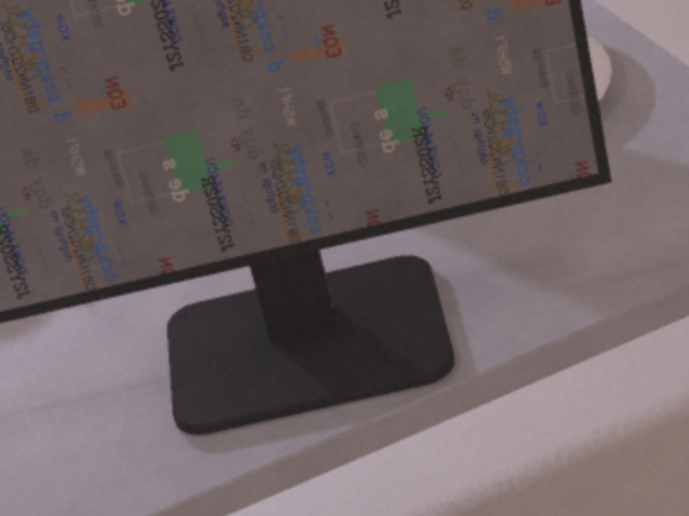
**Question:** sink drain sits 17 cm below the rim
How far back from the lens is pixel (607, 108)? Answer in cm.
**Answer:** 194 cm.

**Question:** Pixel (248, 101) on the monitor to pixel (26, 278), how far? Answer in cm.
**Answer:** 23 cm.

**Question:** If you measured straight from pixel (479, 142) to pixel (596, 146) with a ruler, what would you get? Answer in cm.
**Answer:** 9 cm.

